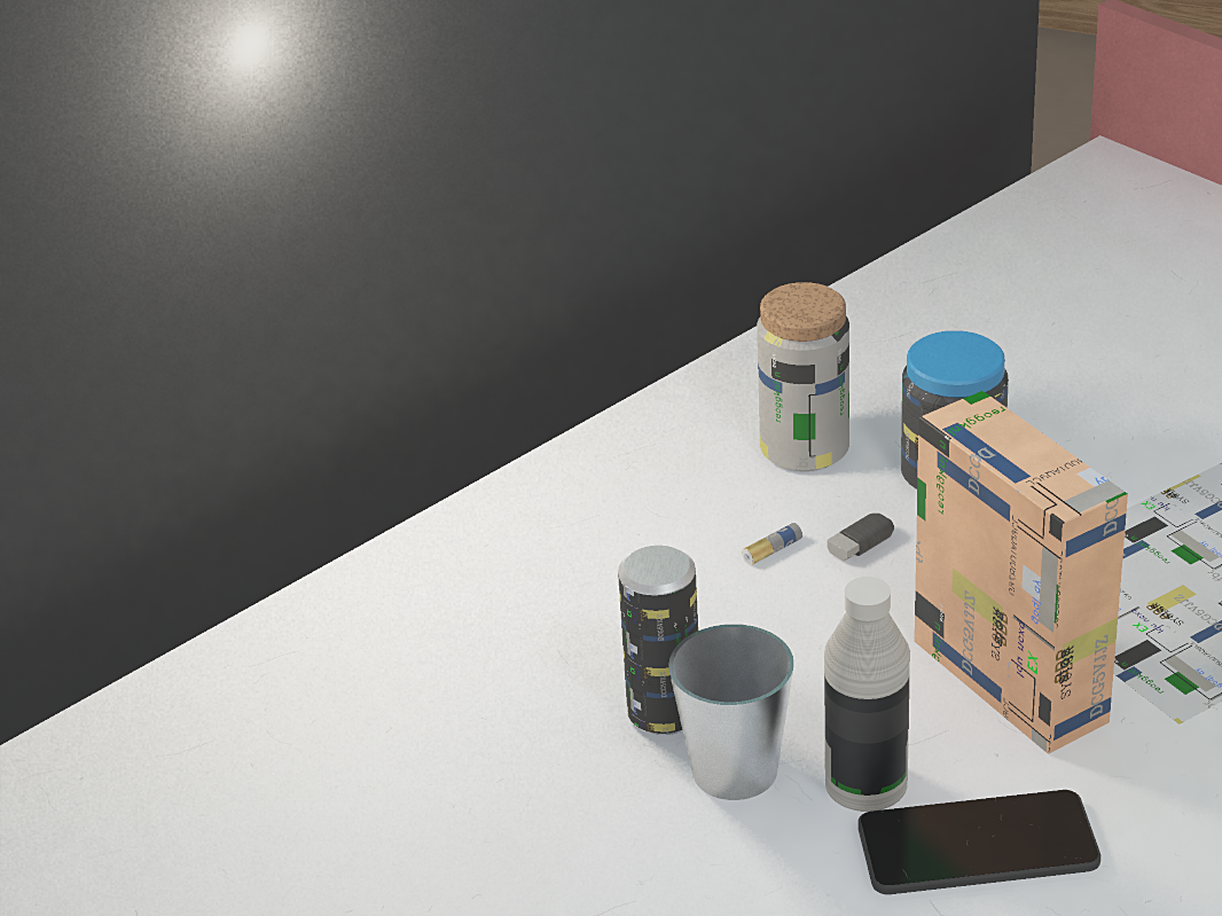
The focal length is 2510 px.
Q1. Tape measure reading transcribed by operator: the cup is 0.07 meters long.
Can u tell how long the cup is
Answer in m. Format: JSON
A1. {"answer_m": 0.07}

